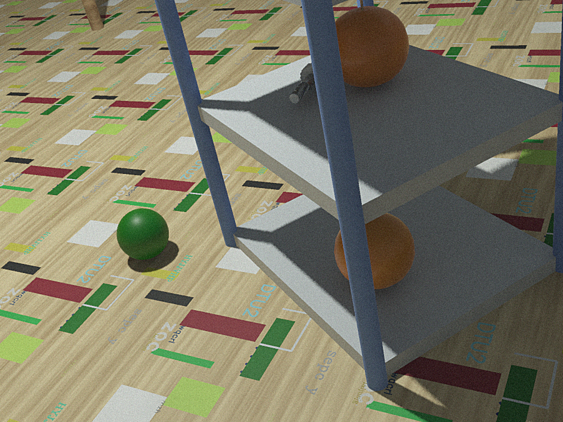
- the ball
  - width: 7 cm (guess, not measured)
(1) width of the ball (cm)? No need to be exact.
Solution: 6 cm
